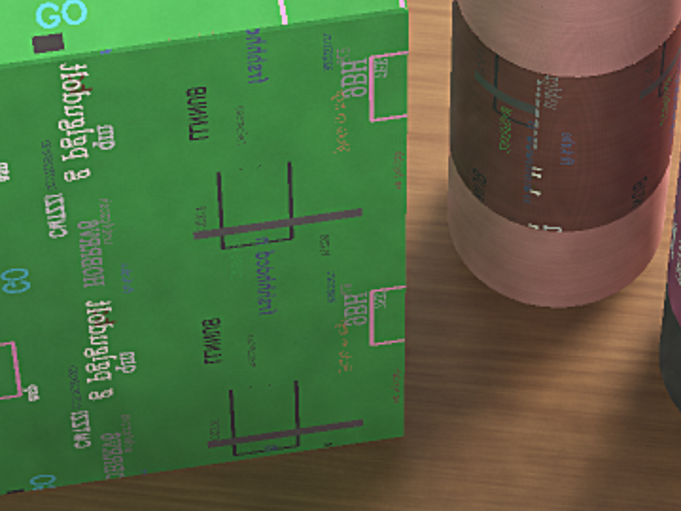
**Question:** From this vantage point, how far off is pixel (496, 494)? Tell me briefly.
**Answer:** 1.177 m, roughly.

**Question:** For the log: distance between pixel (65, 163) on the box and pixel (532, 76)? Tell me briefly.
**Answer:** Straight line: 0.135 m.

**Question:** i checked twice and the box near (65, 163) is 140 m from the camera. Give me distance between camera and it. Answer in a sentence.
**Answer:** It looks closer to 1.042 m, so I'd double-check that 140 m.

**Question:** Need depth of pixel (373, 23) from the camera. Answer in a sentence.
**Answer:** It's about 1.012 m away.

